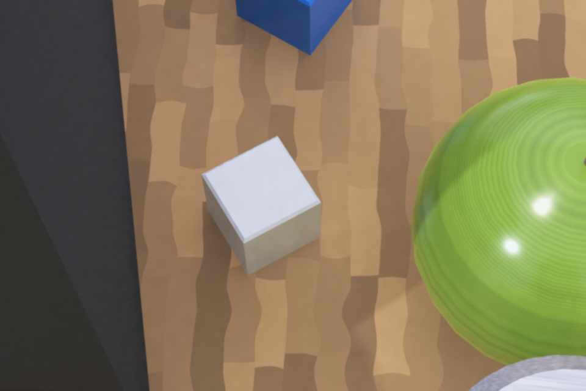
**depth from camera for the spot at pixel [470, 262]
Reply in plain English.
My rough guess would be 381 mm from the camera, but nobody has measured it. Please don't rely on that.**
305 mm or so.

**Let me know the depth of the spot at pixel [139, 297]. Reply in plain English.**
It's about 361 mm away.

